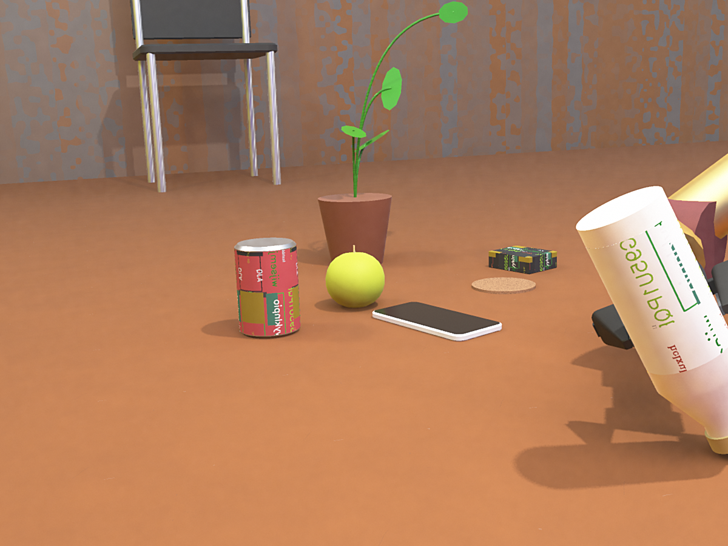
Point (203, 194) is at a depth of 102 in.
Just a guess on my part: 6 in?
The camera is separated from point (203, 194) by 102 in.
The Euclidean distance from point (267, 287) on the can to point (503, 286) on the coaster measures 15 in.
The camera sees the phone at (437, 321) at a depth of 40 in.
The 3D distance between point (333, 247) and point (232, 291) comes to 9 in.
